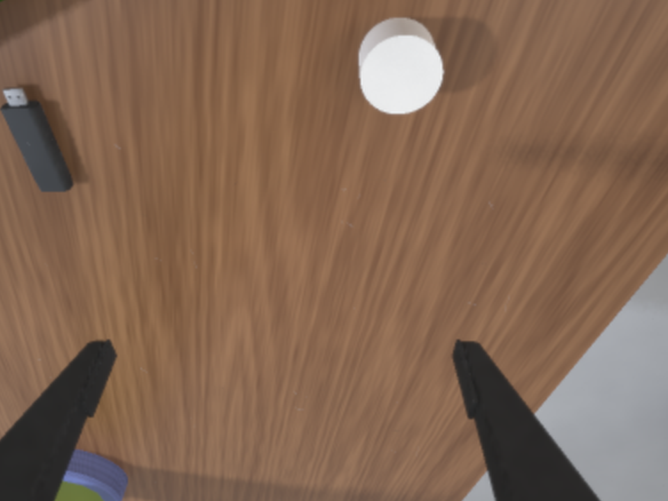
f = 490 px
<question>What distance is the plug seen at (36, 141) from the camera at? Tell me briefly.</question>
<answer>Looks like 0.197 m.</answer>
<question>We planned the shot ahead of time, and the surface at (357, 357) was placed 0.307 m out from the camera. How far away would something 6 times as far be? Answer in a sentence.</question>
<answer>It works out to 1.842 m.</answer>
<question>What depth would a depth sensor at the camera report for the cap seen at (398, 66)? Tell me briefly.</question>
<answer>Depth: 0.164 m.</answer>
